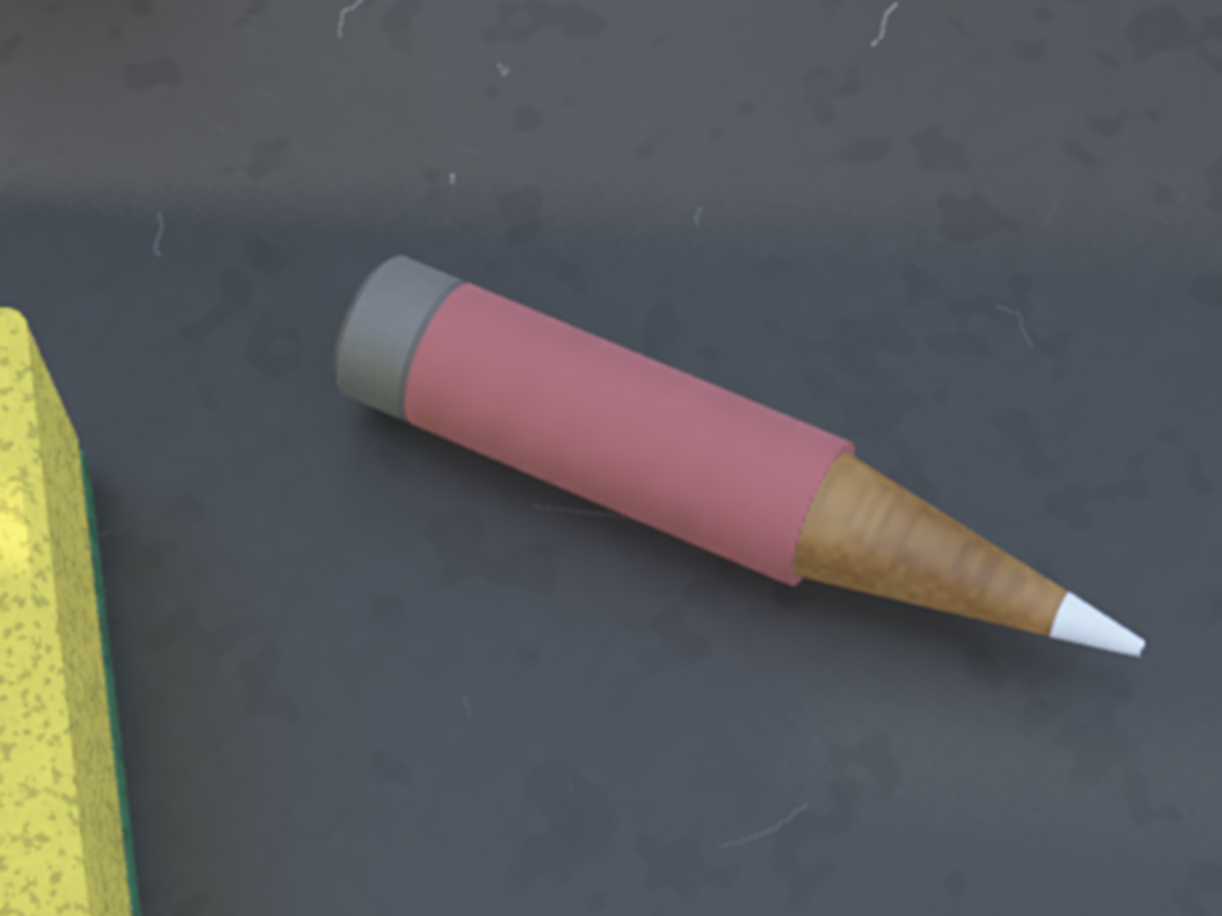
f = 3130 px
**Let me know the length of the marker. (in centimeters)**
Approx. 10.3 centimeters.

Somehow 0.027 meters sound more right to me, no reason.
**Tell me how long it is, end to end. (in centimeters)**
Approx. 10.3 centimeters.

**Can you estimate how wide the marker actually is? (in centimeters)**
Approx. 1.8 centimeters.

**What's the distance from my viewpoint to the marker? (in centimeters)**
Approx. 36.7 centimeters.

